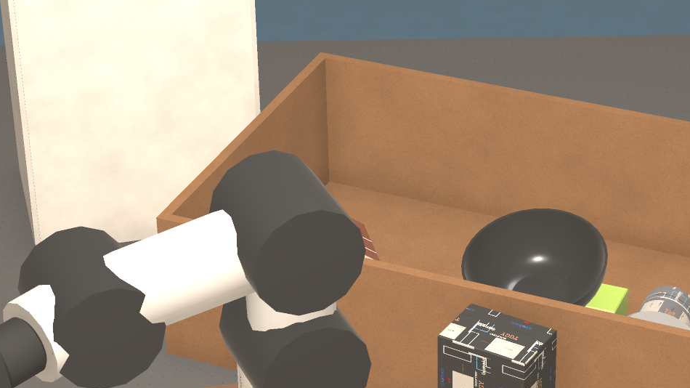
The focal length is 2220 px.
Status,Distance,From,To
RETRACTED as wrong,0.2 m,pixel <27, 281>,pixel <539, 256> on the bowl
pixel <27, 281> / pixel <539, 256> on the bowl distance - 0.61 m
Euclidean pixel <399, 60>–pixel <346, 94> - 0.36 m
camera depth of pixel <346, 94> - 2.59 m
